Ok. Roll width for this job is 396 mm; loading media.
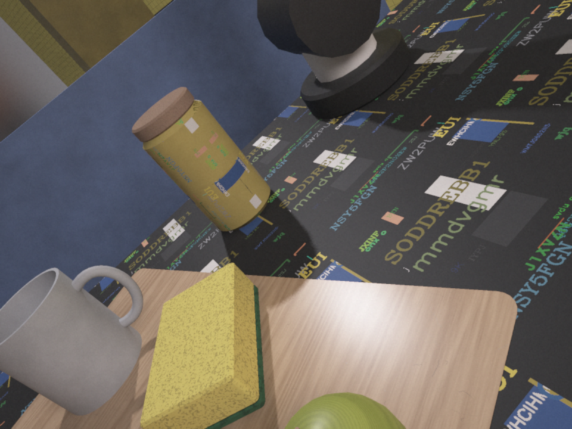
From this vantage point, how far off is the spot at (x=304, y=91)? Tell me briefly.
About 558 mm.
